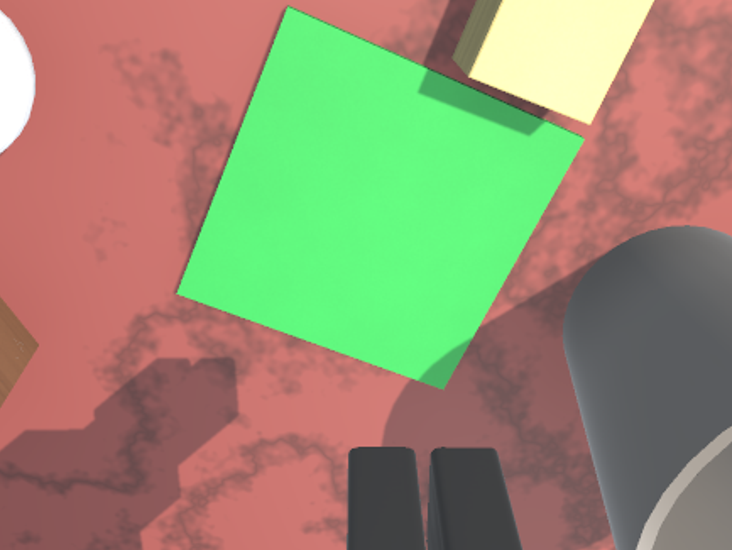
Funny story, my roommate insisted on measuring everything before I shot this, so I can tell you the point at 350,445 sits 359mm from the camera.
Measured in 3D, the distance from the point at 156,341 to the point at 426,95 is 148mm.
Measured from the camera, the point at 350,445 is 359mm away.
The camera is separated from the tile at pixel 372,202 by 306mm.
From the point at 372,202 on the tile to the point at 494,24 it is 83mm.
